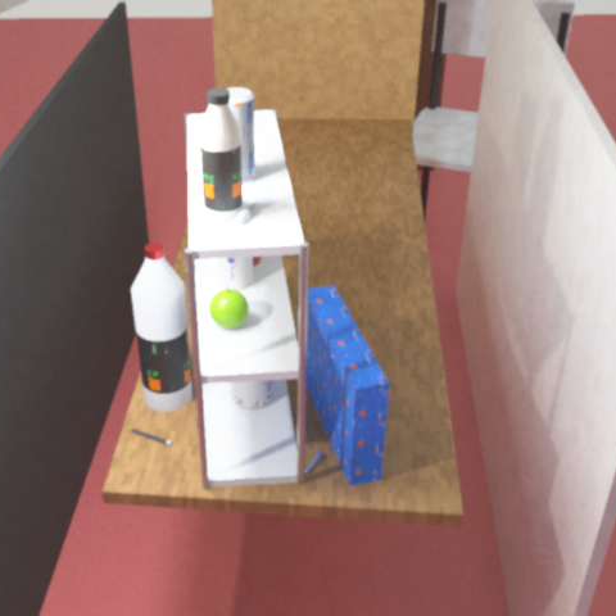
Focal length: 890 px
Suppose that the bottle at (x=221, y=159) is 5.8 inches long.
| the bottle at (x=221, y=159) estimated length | 5.8 inches |
